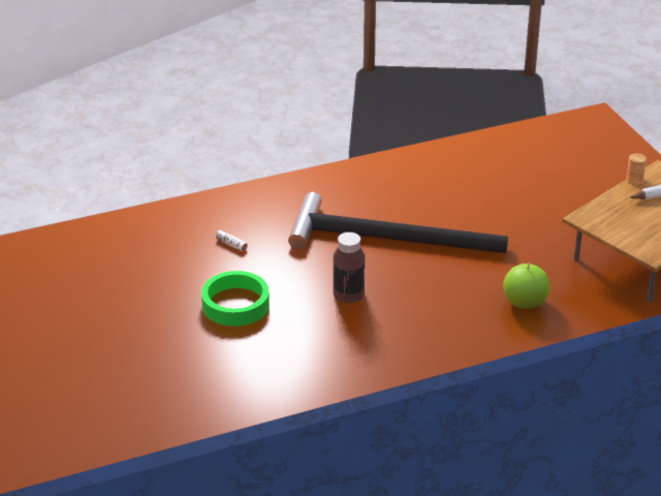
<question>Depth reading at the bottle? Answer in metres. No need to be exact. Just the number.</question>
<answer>2.1</answer>
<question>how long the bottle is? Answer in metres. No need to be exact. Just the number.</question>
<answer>0.1</answer>
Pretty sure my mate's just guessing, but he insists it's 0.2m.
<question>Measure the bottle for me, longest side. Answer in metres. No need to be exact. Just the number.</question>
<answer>0.1</answer>
